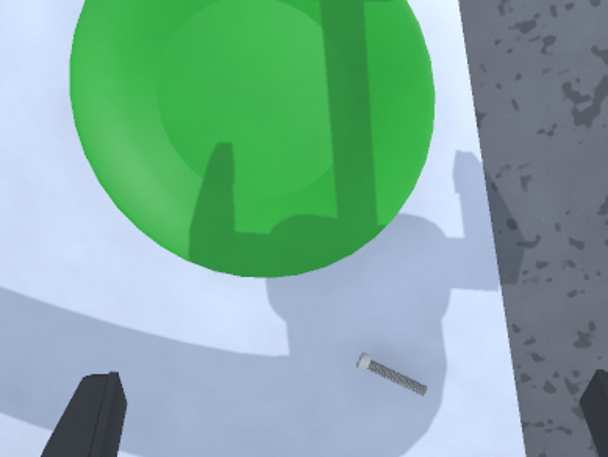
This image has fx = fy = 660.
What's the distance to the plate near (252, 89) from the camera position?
About 30.4 cm.
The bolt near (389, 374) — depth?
About 34.8 cm.
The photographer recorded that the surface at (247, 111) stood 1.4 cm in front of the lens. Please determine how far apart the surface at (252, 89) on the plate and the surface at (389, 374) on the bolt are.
About 16.2 cm.
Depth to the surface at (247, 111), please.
Roughly 30.8 cm. The 1.4 cm figure must have the wrong number or unit.
